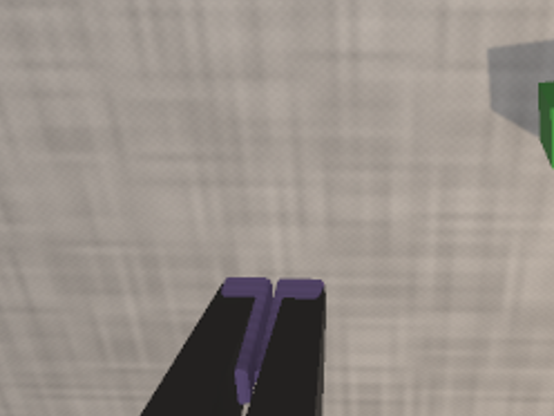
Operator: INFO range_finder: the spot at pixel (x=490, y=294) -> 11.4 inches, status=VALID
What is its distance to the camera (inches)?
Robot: 11.4 inches
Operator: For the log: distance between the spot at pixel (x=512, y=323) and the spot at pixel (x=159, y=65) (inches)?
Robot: 7.7 inches
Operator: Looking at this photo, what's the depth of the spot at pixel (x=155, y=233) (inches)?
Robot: 11.7 inches
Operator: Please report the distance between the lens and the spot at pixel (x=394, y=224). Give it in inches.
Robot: 10.9 inches
